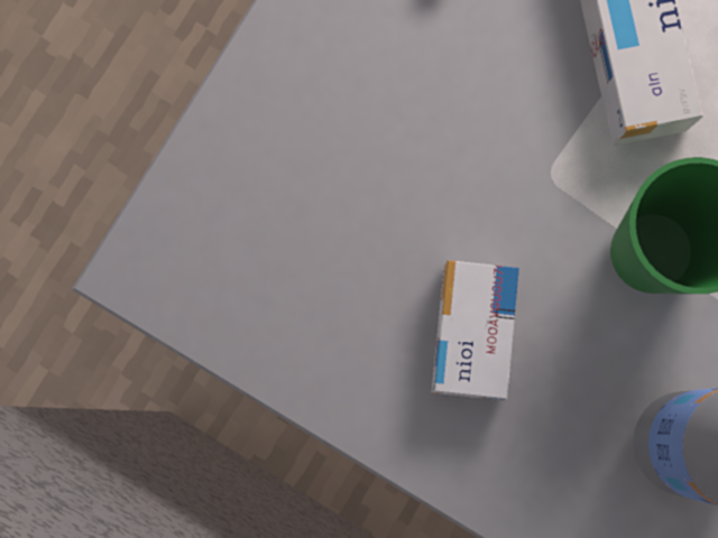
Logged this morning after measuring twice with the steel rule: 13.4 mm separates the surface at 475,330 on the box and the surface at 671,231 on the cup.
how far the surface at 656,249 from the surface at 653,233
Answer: Straight line: 0.9 centimetres.
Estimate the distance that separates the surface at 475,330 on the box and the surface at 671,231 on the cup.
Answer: I think there's been a mix-up: it looks like 13.4 centimetres, not 13.4 mm.
